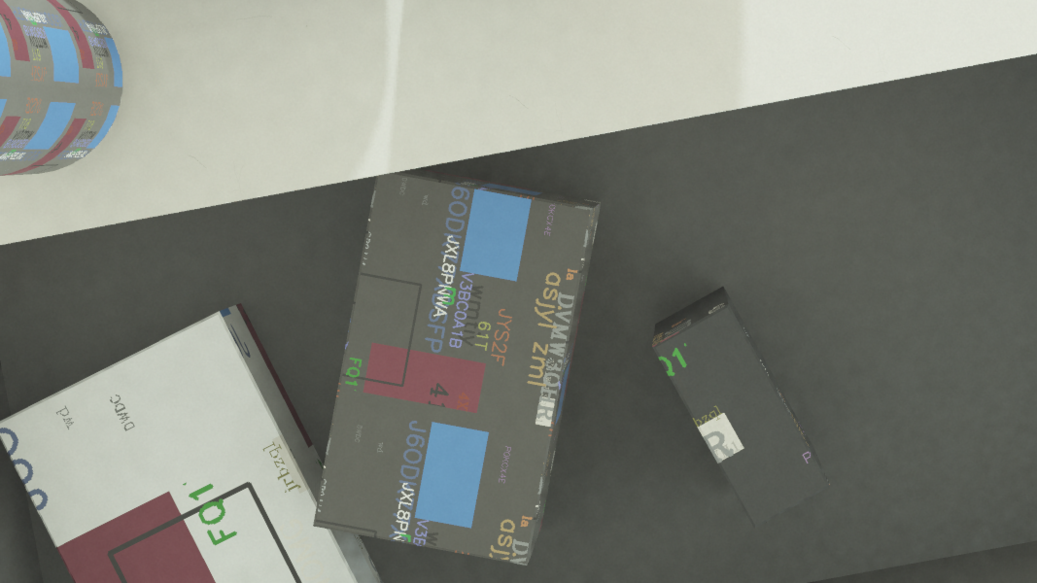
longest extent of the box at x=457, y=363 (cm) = 12
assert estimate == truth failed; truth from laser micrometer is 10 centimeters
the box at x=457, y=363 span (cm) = 10
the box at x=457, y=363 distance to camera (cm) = 57
